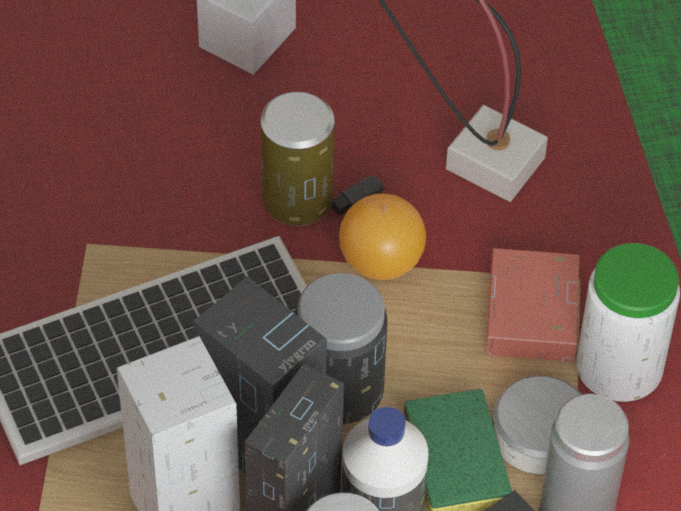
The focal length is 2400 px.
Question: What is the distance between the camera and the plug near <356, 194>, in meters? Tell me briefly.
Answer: 2.24 m.

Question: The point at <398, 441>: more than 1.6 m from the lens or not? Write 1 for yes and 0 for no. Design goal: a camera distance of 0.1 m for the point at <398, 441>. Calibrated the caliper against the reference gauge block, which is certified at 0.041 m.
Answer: 1

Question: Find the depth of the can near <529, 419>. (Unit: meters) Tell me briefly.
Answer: That's 2.07 m.

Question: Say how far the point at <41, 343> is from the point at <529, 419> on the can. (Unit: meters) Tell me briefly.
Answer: ~0.44 m

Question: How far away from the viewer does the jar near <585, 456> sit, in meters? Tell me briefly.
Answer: Around 1.91 m.

